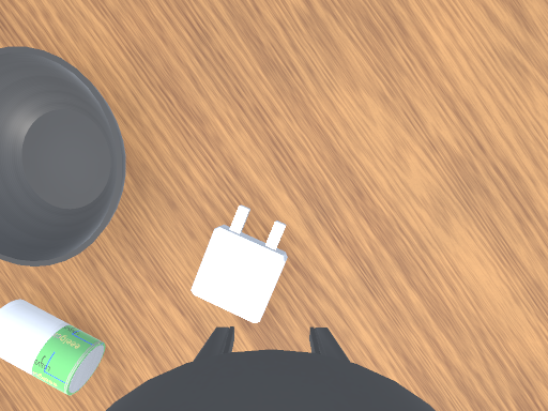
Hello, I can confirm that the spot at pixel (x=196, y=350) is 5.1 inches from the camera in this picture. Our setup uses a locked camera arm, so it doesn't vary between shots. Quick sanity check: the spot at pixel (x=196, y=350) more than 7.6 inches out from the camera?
no
